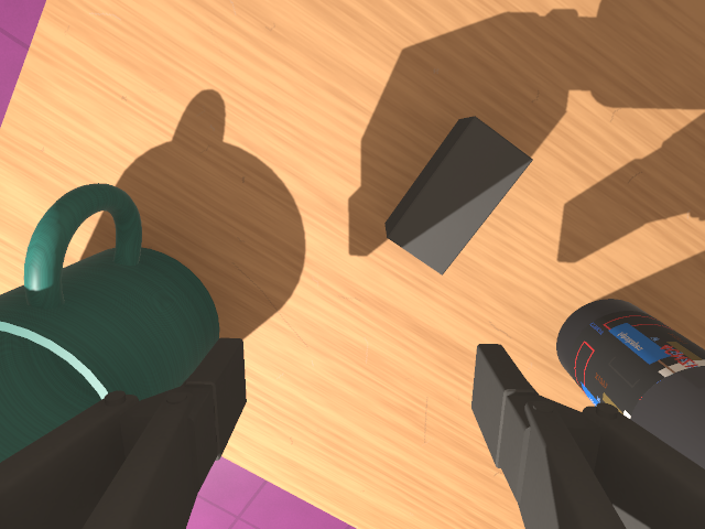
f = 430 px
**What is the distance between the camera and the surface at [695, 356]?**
0.151 m

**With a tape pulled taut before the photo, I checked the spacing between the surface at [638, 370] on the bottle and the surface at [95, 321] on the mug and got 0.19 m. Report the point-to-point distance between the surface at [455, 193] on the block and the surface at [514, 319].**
0.081 m

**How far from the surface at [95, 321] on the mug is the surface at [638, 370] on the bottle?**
0.19 m

